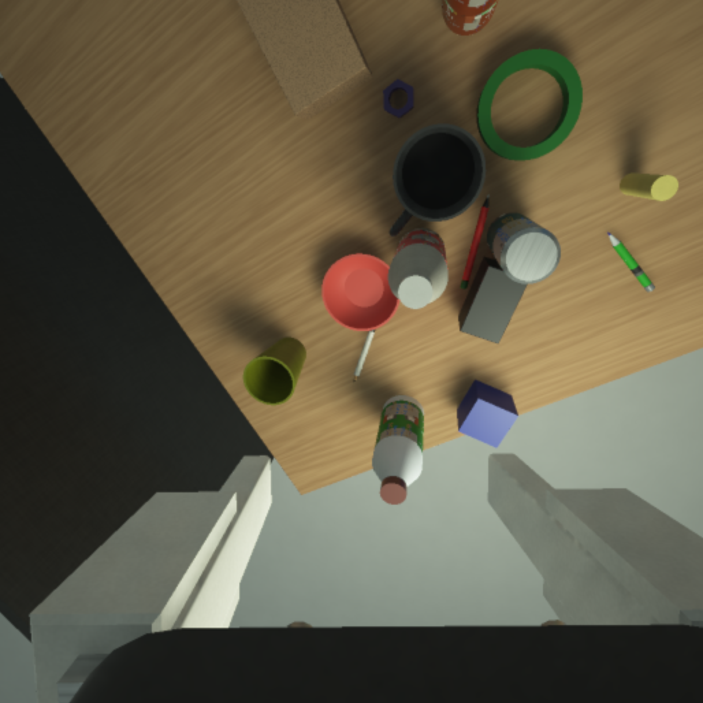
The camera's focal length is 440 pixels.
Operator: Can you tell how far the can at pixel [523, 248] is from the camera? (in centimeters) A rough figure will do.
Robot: 41
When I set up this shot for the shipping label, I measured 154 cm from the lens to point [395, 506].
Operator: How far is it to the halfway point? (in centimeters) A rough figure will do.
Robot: 77
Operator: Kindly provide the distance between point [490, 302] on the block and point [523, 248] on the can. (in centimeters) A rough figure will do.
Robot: 11
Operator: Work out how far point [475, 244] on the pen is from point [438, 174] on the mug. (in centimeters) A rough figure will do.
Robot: 9
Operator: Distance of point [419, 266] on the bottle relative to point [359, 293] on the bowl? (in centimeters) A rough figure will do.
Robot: 19
